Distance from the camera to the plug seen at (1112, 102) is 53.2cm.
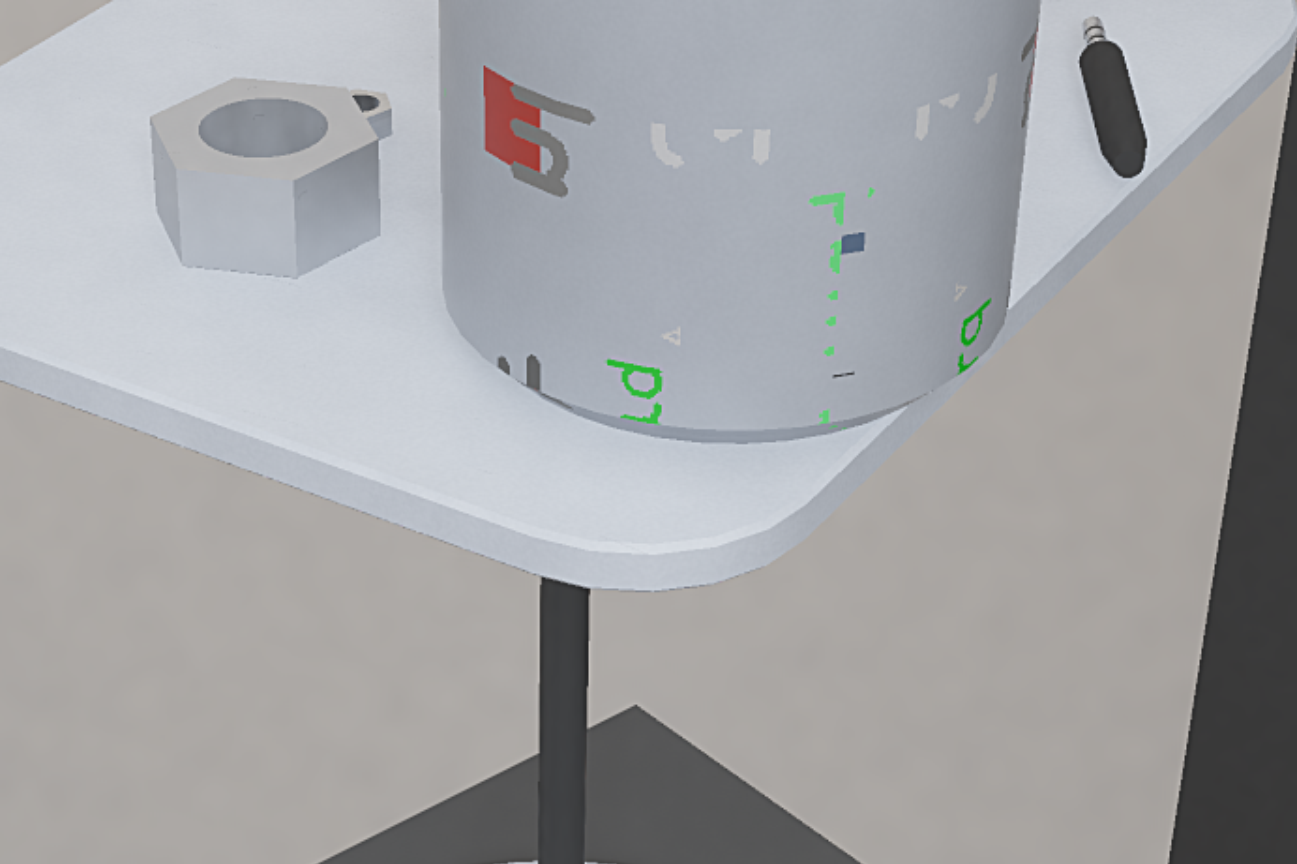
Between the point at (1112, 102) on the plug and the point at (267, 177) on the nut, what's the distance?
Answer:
14.1cm
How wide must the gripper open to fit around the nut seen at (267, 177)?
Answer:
3.4cm
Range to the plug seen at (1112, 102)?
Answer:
53.2cm
